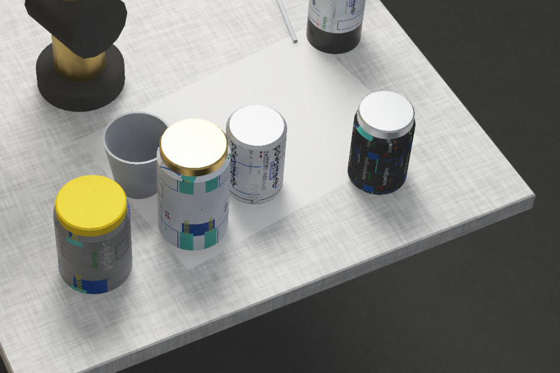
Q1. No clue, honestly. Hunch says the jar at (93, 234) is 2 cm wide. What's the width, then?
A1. 9 cm.

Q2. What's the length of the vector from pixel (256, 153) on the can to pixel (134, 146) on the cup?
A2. 18 cm.

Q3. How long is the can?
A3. 13 cm.

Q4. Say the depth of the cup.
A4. 183 cm.

